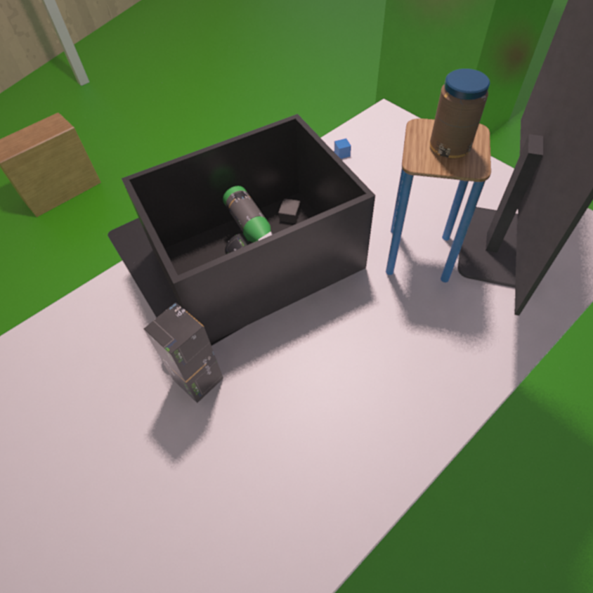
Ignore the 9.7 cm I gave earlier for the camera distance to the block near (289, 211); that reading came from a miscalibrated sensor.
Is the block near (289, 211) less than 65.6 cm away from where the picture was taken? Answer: nope
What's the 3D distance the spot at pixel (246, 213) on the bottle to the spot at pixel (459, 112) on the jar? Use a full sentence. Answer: The segment joining the spot at pixel (246, 213) on the bottle and the spot at pixel (459, 112) on the jar has a length of 46 cm.
